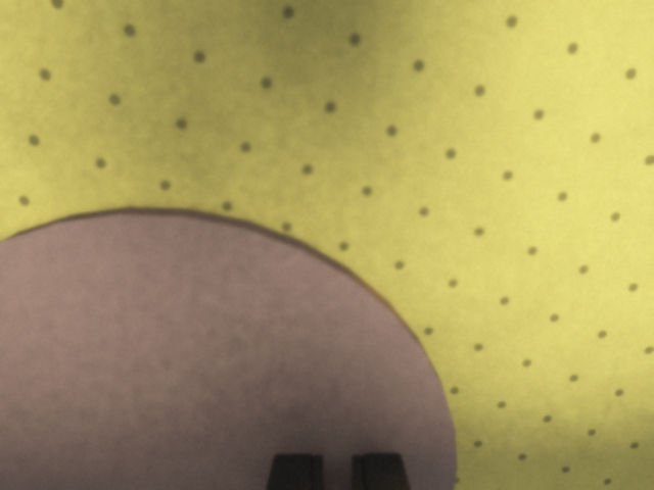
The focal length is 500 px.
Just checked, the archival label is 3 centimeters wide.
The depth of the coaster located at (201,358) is 8 centimeters.
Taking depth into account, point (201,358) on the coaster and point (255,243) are 2 centimeters apart.
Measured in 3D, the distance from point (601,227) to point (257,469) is 7 centimeters.
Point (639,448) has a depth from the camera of 9 centimeters.
